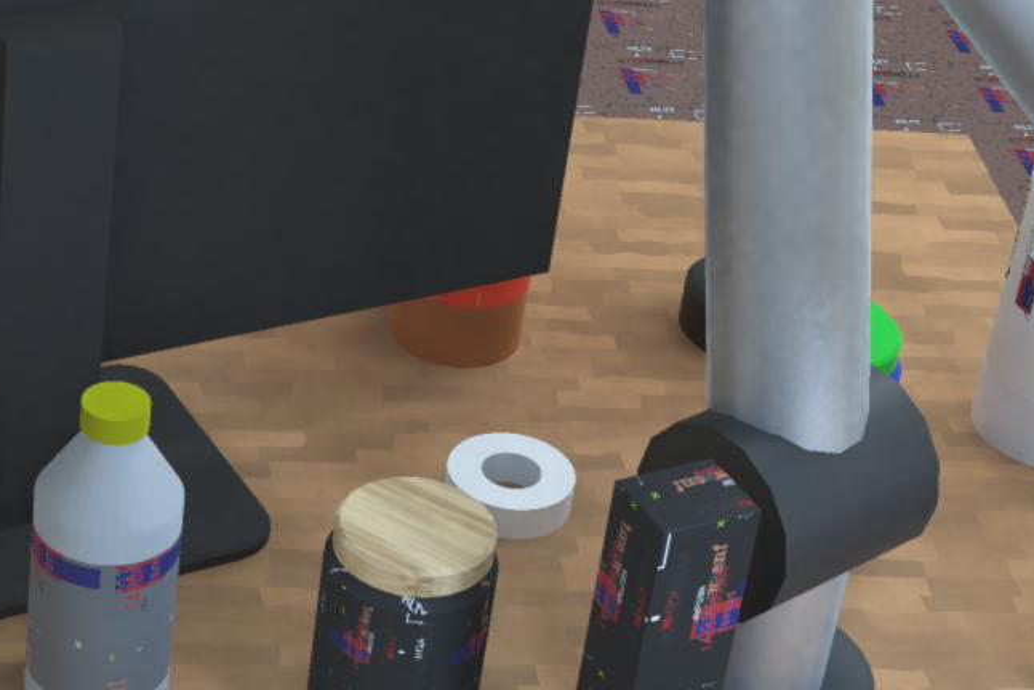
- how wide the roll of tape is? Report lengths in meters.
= 0.07
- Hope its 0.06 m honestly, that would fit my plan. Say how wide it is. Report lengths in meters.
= 0.07
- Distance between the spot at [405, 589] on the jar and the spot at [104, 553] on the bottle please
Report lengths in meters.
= 0.13
